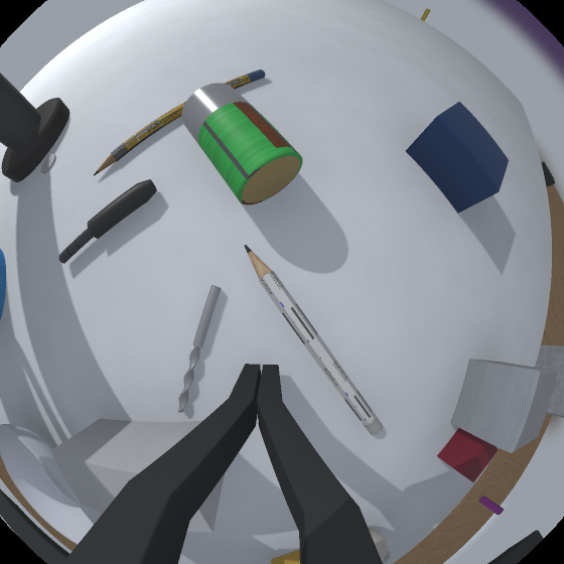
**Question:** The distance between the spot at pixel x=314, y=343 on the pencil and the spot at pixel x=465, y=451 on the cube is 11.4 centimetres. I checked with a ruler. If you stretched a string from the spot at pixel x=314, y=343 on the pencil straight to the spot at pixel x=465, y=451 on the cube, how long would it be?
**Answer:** As the crow flies, the spot at pixel x=314, y=343 on the pencil to the spot at pixel x=465, y=451 on the cube is 11.4 centimetres.

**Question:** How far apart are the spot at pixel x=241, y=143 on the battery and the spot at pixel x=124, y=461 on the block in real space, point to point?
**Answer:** The vector from the spot at pixel x=241, y=143 on the battery to the spot at pixel x=124, y=461 on the block has a length of 11.1 centimetres.

